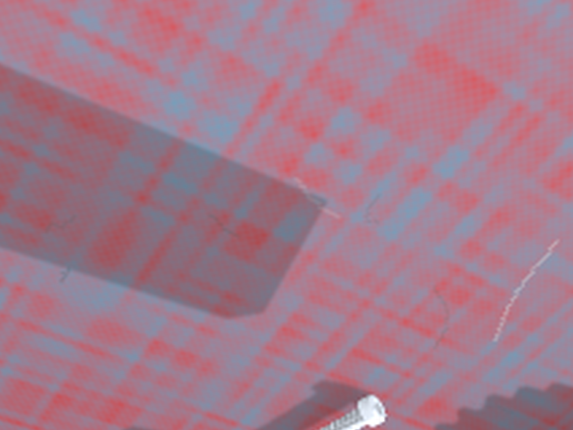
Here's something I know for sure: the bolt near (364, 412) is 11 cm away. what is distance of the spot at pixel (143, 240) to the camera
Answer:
Approximately 10 cm.
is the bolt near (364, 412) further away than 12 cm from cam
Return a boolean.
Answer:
False
